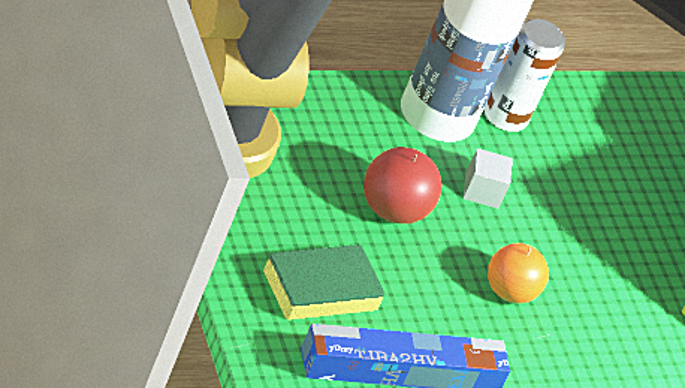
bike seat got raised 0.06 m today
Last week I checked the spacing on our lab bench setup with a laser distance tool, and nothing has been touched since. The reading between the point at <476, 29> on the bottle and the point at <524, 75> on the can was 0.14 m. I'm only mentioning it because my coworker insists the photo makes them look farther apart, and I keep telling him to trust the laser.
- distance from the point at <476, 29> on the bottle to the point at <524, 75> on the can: 0.14 m.
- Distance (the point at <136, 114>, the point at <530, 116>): 0.92 m.
